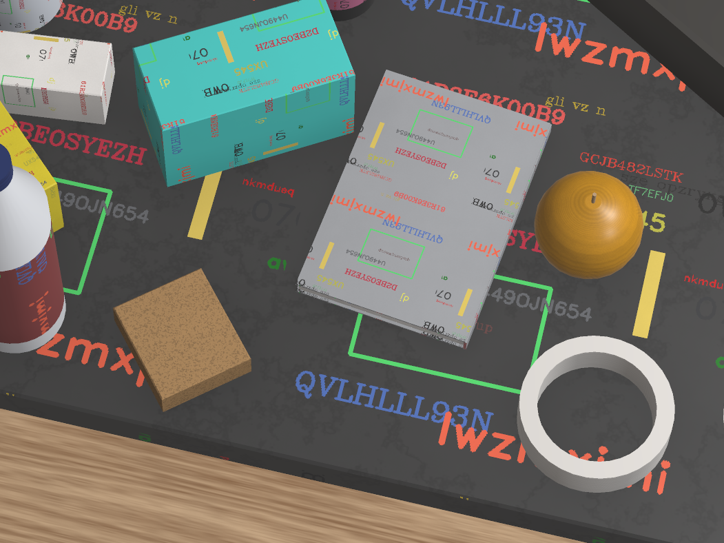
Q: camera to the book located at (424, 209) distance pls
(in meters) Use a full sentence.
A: The z-distance from the camera to the book located at (424, 209) is 1.92 m.
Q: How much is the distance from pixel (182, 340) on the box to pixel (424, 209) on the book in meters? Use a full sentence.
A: Going straight from pixel (182, 340) on the box to pixel (424, 209) on the book covers 0.19 m.
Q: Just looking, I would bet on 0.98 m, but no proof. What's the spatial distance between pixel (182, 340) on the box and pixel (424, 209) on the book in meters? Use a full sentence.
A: The vector from pixel (182, 340) on the box to pixel (424, 209) on the book has a length of 0.19 m.
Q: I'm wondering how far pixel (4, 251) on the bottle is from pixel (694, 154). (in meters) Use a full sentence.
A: The straight-line distance between pixel (4, 251) on the bottle and pixel (694, 154) is 0.49 m.
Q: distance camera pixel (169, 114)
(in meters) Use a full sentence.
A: The distance from the camera to pixel (169, 114) is 1.87 m.
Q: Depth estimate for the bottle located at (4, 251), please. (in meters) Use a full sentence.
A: The bottle located at (4, 251) is at a depth of 1.75 m.
